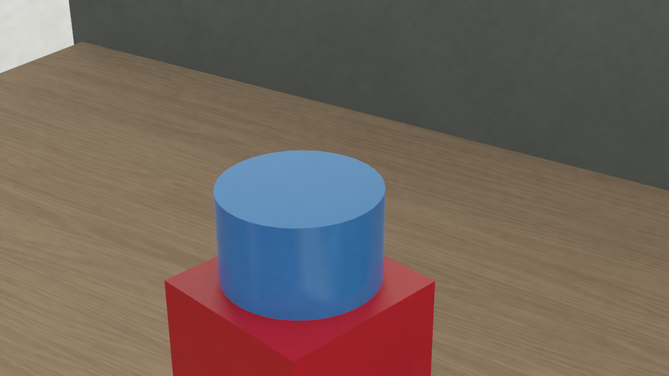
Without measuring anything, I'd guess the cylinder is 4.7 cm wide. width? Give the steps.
Depth: about 25.1 cm
Endpoints: (216, 235), (384, 235)
Size in the image = 384 - 216 = 168 px
Focal length: about 1070 px
Actual size = depth * size in the image / focal length = 25.1 * 168 / 1070 = 3.9 cm
